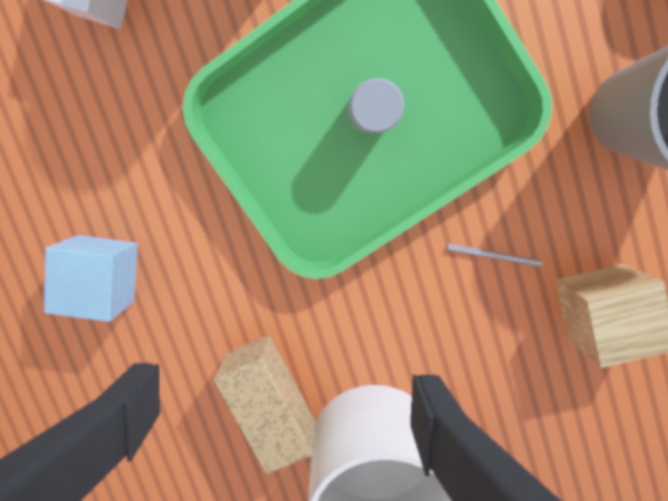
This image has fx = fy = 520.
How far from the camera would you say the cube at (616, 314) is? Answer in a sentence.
The z-distance from the camera to the cube at (616, 314) is 0.313m.
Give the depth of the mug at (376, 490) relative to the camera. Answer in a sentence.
The z-distance from the camera to the mug at (376, 490) is 0.381m.
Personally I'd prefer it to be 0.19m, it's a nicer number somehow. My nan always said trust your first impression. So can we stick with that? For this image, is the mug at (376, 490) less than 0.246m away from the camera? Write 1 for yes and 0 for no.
0
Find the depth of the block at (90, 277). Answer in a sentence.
The depth of the block at (90, 277) is 0.307m.
